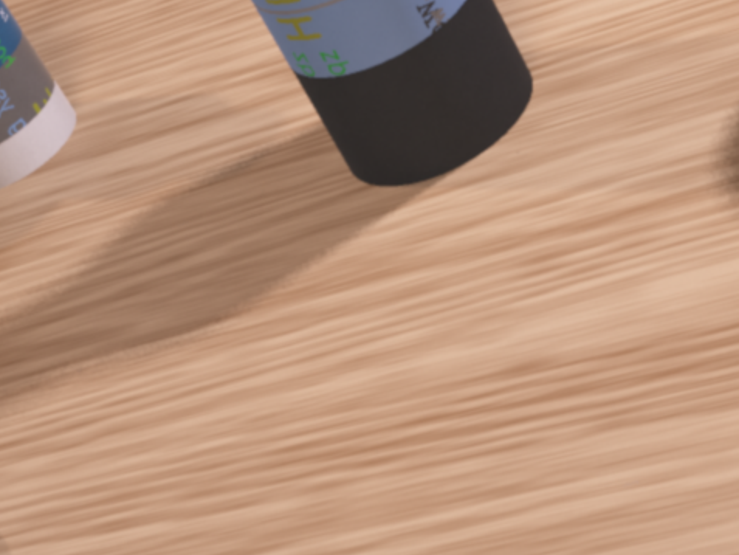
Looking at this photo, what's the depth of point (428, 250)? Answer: It's roughly 56.9 cm from the lens.
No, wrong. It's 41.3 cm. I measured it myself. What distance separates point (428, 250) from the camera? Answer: It's 41.3 cm.
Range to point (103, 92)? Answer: The camera is 53.8 cm from point (103, 92).
